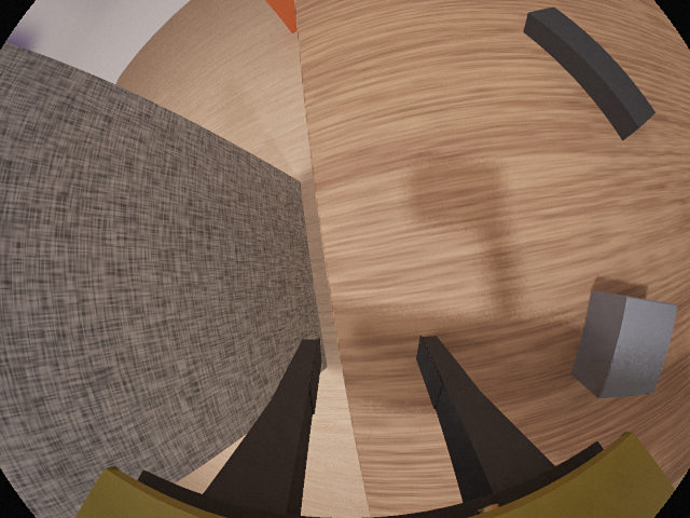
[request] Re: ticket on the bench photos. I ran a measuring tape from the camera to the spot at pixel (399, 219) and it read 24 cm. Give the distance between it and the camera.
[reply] 24 cm
